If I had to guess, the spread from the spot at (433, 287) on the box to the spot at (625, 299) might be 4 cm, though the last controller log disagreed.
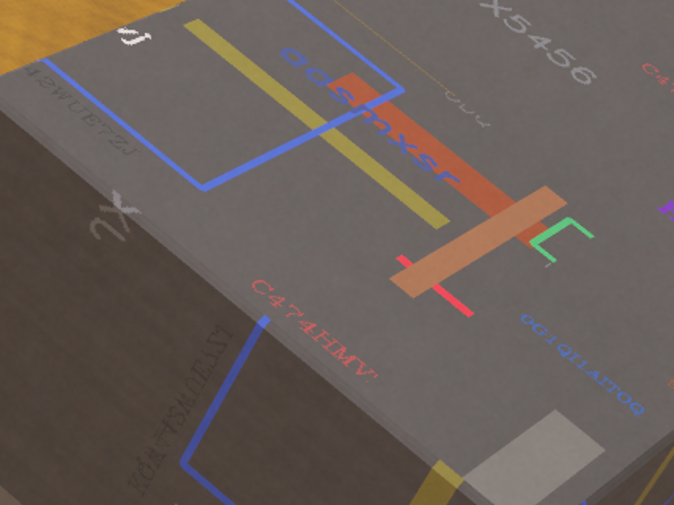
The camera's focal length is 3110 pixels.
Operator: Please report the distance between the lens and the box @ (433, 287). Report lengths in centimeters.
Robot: The depth is 32.6 cm.
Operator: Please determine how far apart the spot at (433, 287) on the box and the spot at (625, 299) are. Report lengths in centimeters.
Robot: Estimated: 2.6 cm.
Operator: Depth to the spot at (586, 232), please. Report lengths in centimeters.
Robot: The depth is 34.9 cm.
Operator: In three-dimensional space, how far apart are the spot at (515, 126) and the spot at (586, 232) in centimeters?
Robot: It's about 1.8 cm.
